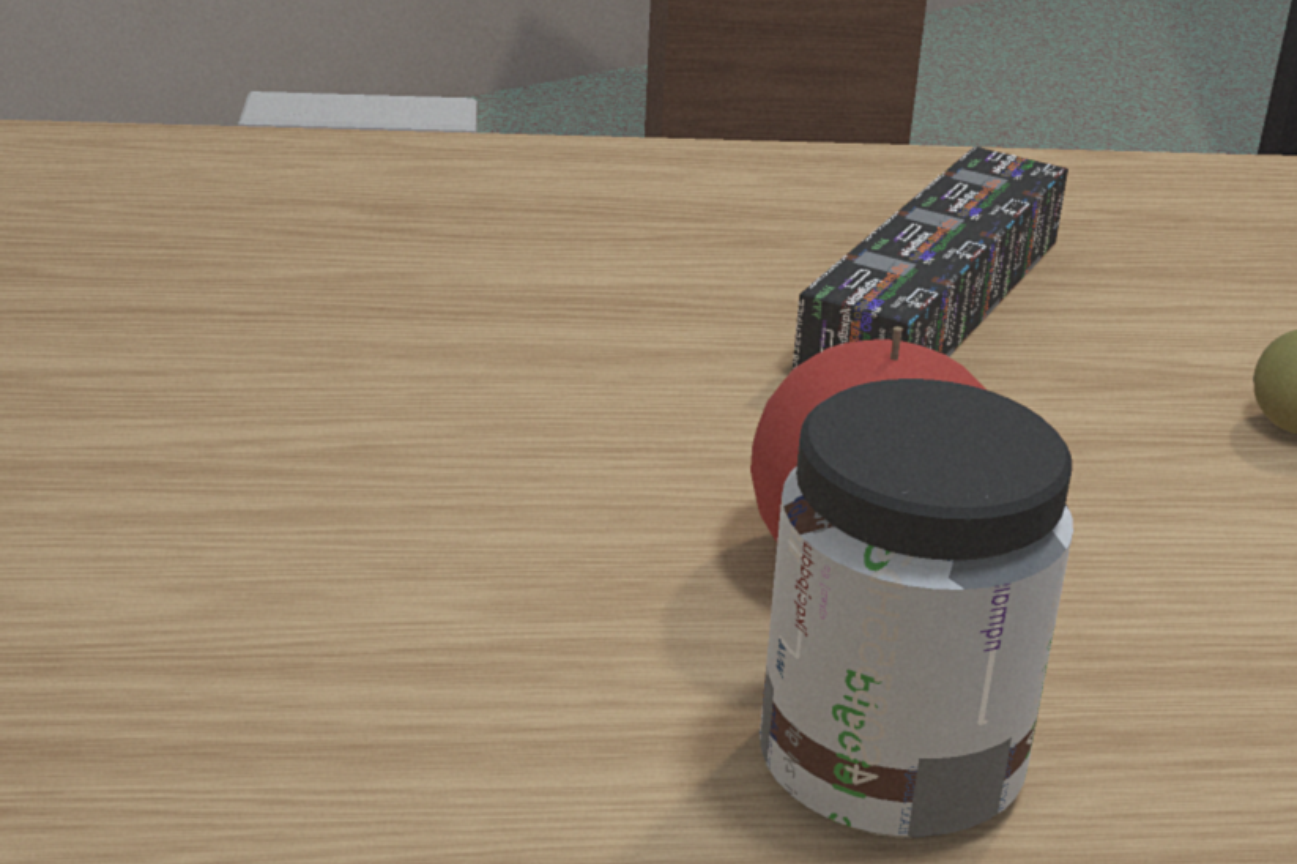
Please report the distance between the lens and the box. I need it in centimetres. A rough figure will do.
73 cm
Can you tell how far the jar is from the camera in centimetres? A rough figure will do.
45 cm
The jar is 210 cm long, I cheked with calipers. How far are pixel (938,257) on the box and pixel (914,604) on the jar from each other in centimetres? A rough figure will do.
31 cm
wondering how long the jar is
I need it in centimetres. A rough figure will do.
I think there's been a mix-up: it looks like 12 cm, not 210 cm.
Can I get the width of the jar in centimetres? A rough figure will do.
7 cm
